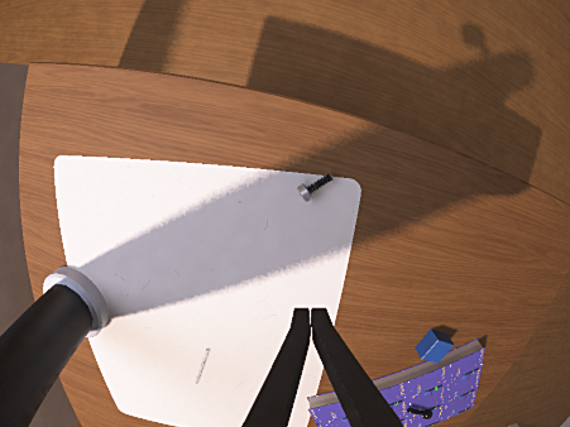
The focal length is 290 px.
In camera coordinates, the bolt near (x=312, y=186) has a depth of 9.3 inches.
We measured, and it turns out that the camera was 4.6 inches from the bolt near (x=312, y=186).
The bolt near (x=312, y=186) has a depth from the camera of 4.6 inches.
